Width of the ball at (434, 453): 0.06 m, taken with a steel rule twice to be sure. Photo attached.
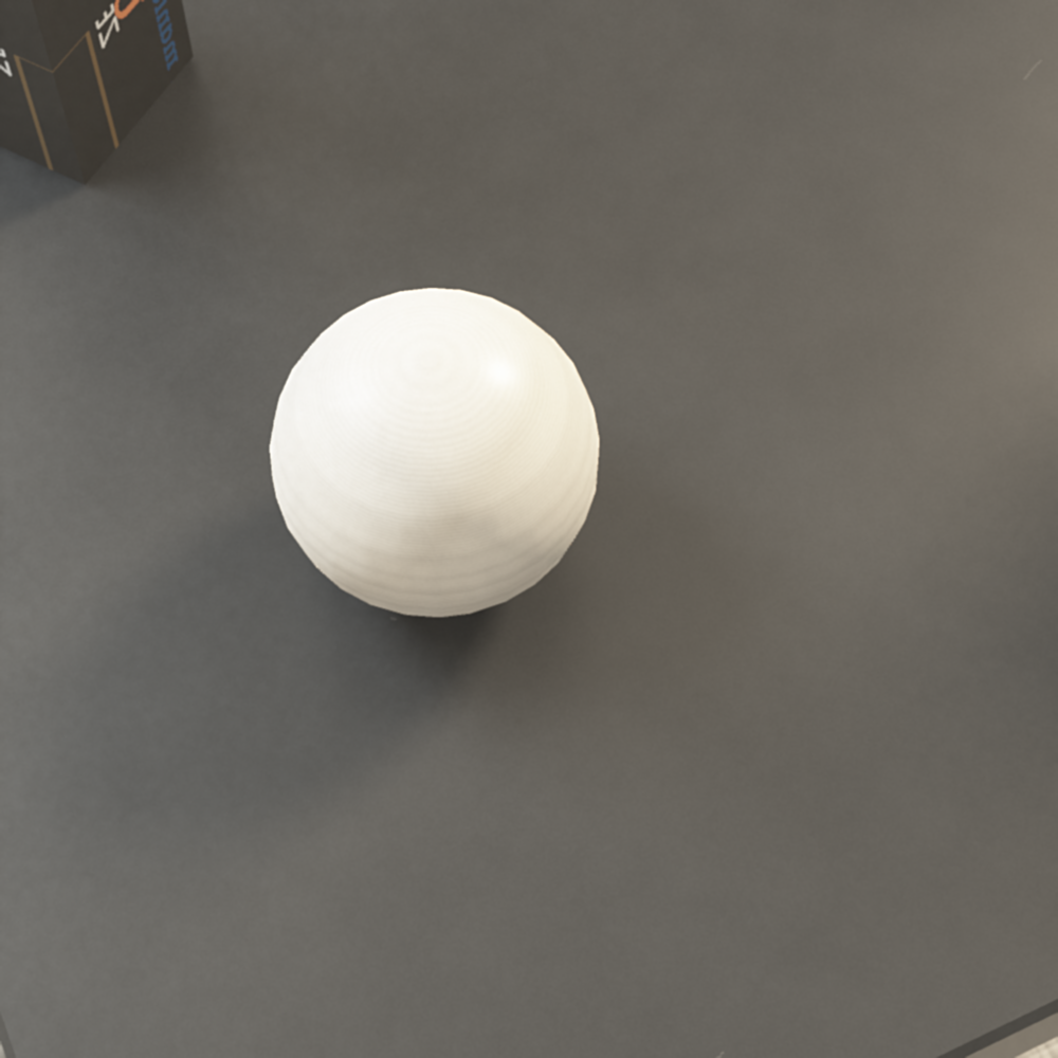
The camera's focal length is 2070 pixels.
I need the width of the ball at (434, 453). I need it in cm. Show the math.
Actual size ≈ 6.0 cm (given)
Answer: 6.0 cm
